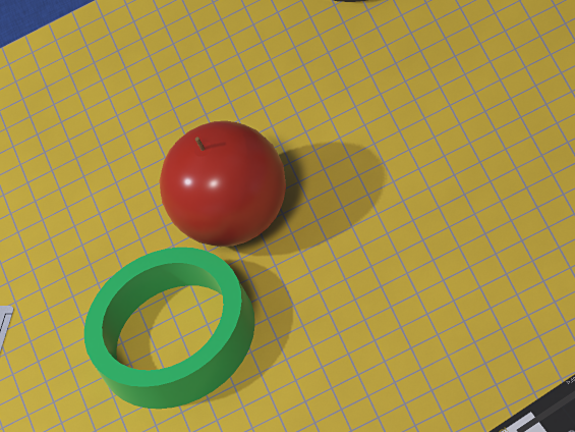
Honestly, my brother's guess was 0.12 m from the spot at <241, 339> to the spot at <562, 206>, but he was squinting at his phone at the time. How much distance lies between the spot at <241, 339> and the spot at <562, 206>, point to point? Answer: 0.2 m.
